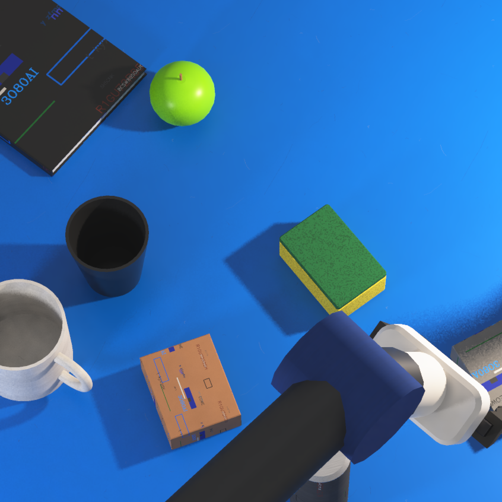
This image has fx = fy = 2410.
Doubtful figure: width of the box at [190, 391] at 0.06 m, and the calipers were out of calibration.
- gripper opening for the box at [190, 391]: 0.07 m
